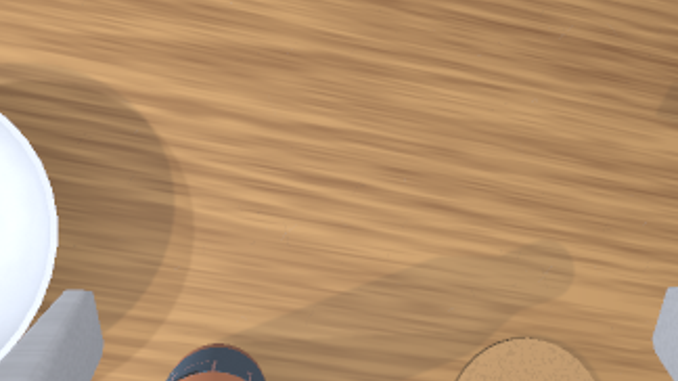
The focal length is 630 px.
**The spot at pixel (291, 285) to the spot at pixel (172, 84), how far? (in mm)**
Approximately 128 millimeters.

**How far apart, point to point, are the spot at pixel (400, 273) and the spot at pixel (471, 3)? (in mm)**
Approximately 169 millimeters.

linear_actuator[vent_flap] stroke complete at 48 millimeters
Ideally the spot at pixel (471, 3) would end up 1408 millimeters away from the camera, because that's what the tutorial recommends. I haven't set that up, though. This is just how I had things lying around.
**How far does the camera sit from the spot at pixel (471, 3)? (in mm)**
Approximately 378 millimeters.

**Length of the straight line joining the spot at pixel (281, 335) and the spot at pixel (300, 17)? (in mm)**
Approximately 178 millimeters.

